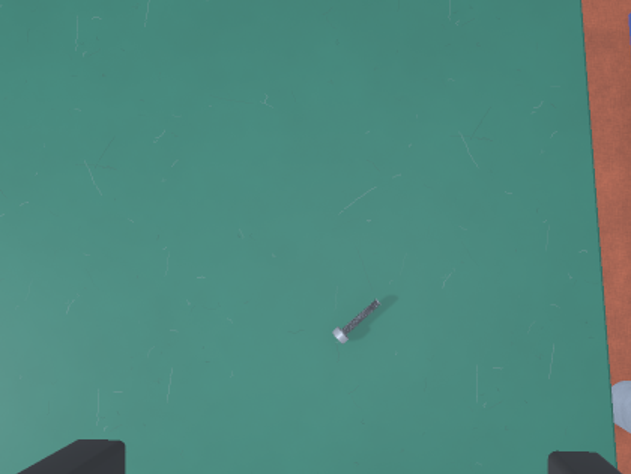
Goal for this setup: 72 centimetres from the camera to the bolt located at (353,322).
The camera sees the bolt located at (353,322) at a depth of 40 centimetres.
